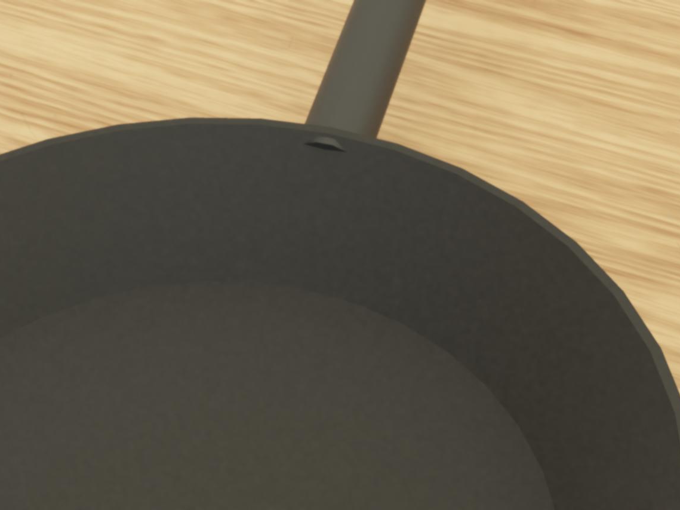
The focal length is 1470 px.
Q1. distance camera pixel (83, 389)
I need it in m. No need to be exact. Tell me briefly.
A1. In camera coordinates, pixel (83, 389) has a depth of 0.41 metres.

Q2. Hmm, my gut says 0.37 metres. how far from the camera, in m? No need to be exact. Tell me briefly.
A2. Pixel (83, 389) is at a depth of 0.41 metres.

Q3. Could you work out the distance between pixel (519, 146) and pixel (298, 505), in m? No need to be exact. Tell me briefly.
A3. The distance from pixel (519, 146) to pixel (298, 505) is 0.17 metres.

